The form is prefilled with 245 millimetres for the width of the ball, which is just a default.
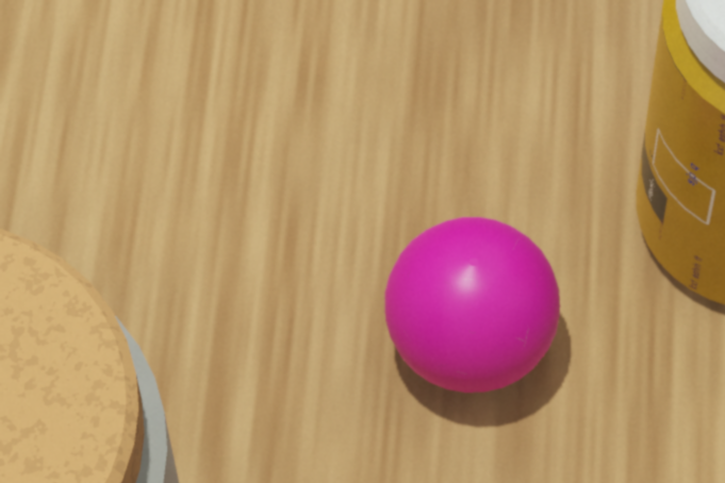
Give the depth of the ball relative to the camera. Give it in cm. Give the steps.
Actual size ≈ 4.2 cm
Endpoints: (385, 304), (559, 304)
Size in the image = 559 − 385 = 174 px
Focal length ≈ 2520 px
Distance from the camera = focal length × actual size ÷ size in the image = 2520 × 4.2 ÷ 174 = 60.8 cm
